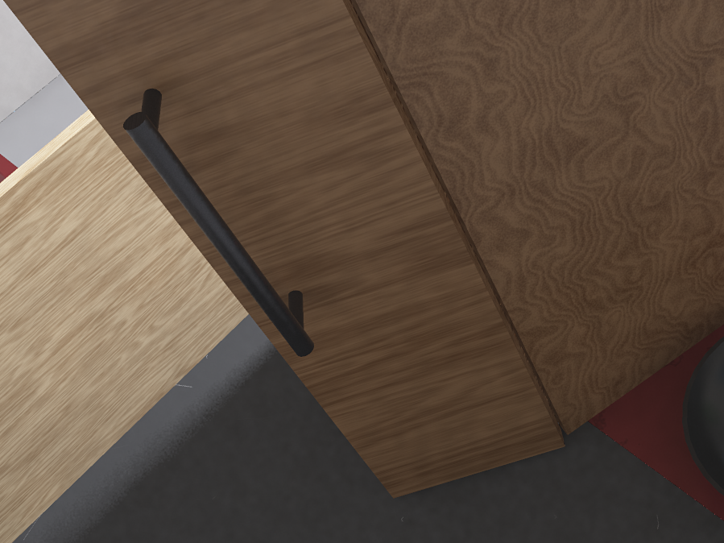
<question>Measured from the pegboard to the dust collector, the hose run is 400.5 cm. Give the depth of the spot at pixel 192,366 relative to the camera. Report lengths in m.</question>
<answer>1.164</answer>
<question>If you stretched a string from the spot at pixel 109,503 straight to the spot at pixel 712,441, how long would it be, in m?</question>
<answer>0.465</answer>
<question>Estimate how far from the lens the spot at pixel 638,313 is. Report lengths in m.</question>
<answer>0.654</answer>
